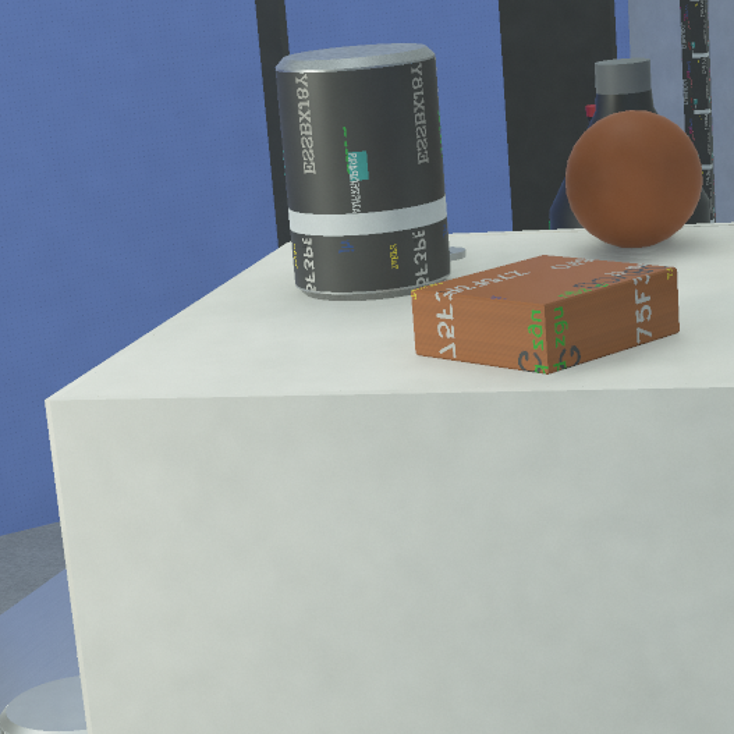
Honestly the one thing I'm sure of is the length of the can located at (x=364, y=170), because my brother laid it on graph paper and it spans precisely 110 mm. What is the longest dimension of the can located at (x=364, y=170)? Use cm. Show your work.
Physical size = 11.0 cm (as stated)
Answer: 11.0 cm
